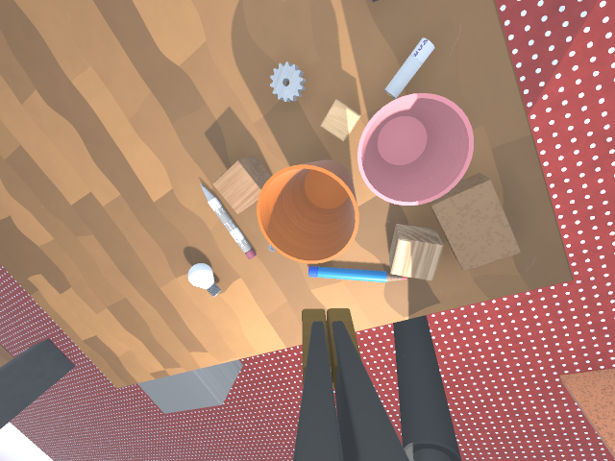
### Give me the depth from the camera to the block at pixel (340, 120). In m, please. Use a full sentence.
The distance from the camera to the block at pixel (340, 120) is 0.262 metres.

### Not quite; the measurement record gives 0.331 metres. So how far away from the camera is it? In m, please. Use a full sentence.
The camera sees the block at pixel (340, 120) at a depth of 0.331 metres.

